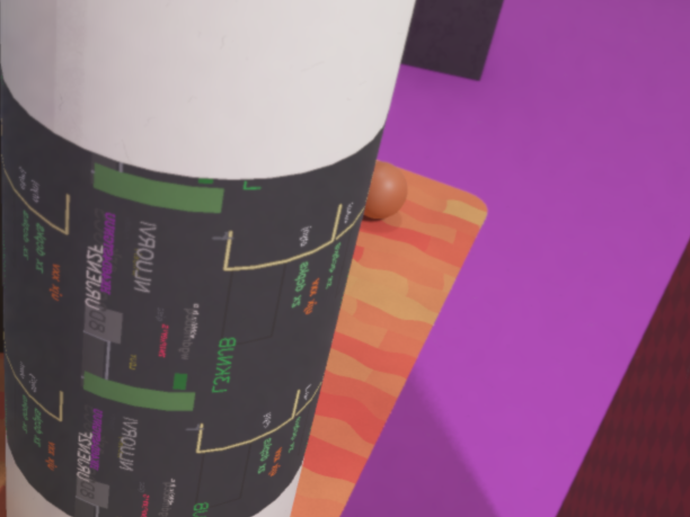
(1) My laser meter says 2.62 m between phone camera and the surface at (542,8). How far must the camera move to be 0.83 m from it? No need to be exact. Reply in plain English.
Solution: That would be 1.79 m.
